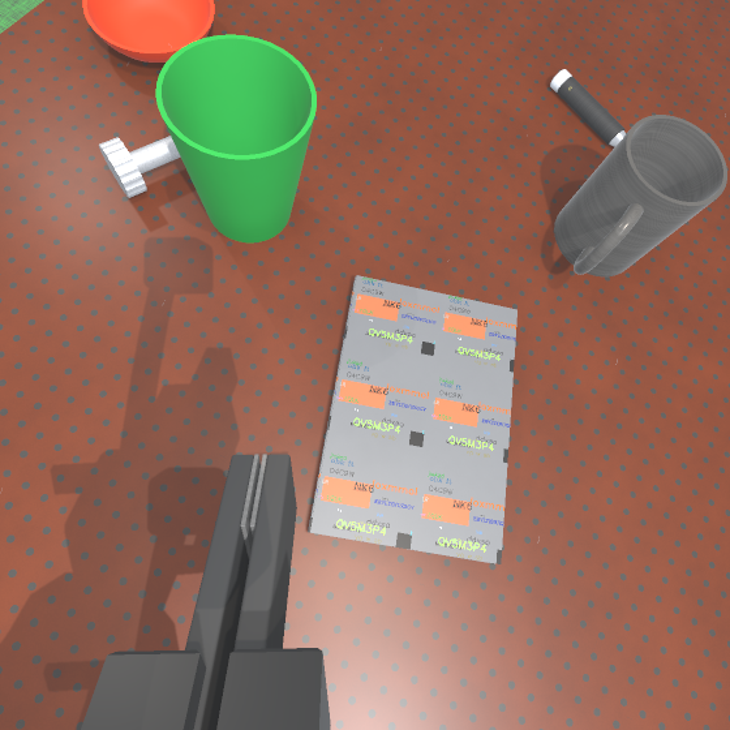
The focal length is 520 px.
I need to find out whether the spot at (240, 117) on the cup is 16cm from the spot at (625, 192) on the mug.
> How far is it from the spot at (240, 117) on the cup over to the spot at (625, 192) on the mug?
26.7cm
